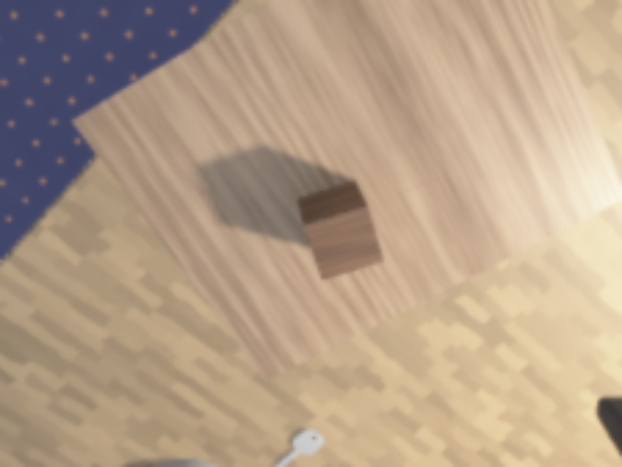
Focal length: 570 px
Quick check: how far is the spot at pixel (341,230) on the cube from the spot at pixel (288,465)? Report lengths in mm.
269
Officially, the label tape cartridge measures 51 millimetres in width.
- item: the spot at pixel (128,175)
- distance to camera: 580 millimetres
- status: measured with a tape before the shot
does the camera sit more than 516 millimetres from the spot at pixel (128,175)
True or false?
true
